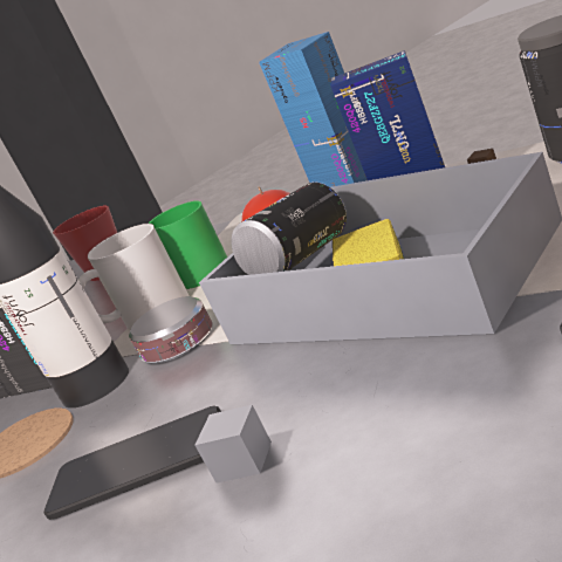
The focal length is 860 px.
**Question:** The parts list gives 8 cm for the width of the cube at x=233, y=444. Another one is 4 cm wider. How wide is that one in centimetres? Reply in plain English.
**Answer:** Going by the figure you gave, it's 12 cm.

